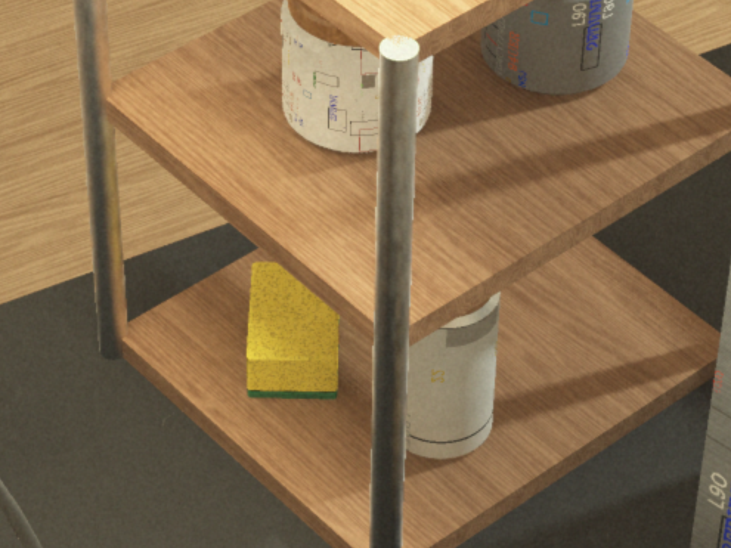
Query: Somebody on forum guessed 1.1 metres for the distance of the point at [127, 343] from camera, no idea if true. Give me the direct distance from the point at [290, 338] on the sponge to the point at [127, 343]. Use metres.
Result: 0.12
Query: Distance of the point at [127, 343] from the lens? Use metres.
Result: 1.8
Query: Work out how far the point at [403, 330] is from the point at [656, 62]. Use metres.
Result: 0.28
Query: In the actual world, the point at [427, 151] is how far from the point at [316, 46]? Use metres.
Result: 0.1
